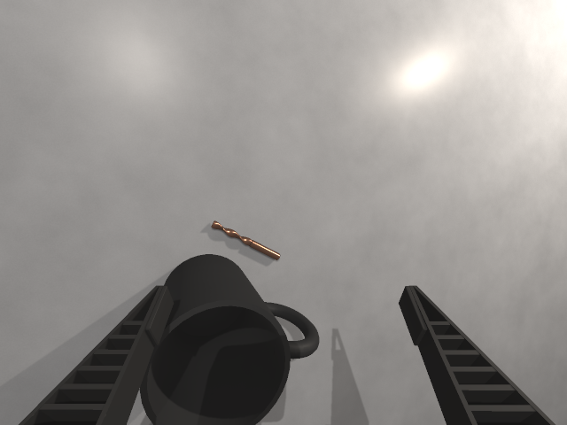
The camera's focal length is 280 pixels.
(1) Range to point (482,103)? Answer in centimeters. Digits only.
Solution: 33.1
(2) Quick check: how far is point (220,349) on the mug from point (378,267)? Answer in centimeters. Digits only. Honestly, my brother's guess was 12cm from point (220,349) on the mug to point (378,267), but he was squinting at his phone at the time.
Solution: 17.7
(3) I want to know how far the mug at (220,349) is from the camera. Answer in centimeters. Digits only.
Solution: 21.8
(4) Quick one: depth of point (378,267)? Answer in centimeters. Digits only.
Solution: 29.9
